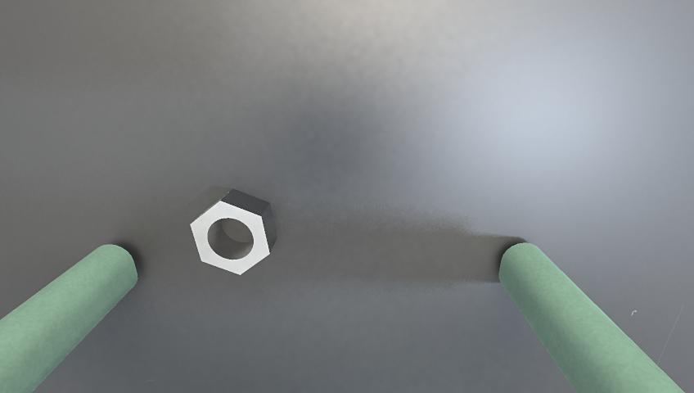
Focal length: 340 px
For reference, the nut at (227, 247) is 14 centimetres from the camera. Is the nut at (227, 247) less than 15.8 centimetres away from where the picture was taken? Yes
